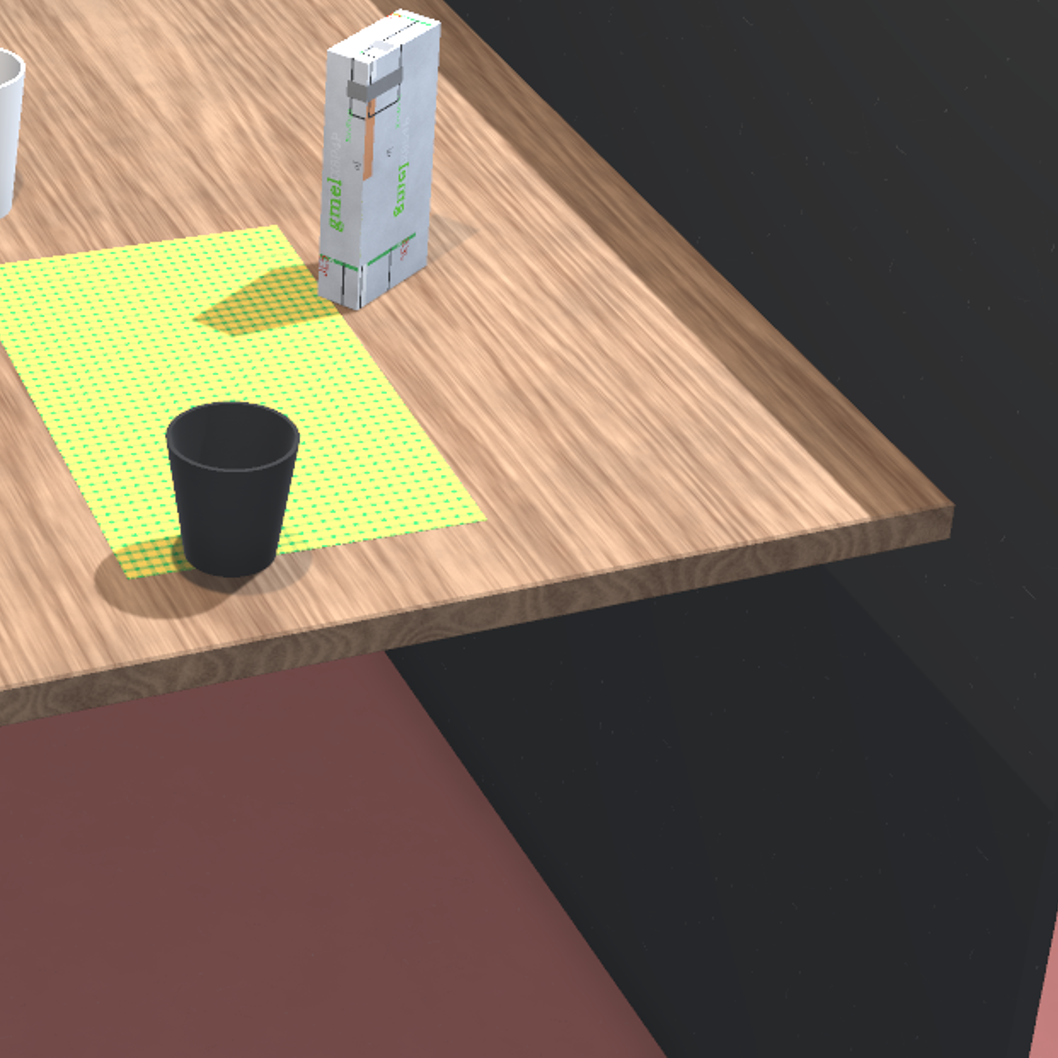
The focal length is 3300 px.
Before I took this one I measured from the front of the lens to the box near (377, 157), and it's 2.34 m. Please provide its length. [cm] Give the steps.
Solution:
Distance = 234.0 cm (from the question)
Edges: (368, 301), (385, 17)
Size in pixels = √((385 - 368)² + (301 - 17)²) = 285 px
Physical size = distance · size in pixels / focal length = 234.0 · 285 / 3300 = 20.2 cm
